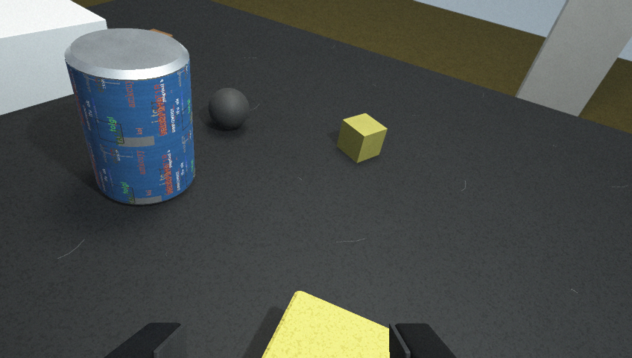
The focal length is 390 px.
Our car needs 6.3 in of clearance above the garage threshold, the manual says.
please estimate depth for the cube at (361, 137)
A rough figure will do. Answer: It's roughly 14 in from the lens.
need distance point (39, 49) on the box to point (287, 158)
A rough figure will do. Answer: Looks like 10 in.
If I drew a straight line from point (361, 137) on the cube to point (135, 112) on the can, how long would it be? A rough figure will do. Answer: Somewhere around 8 in.
